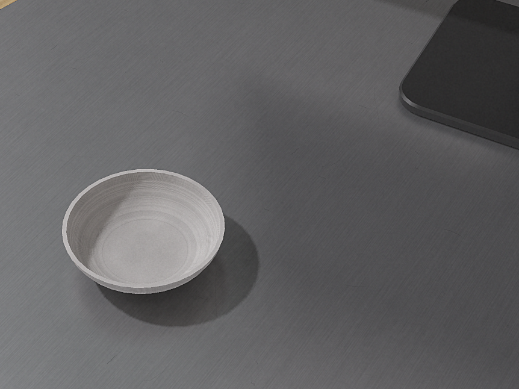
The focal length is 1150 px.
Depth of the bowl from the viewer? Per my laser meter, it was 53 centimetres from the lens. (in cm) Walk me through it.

Distance from the camera ≈ 53.0 cm (given)
So the depth is 53.0 cm.
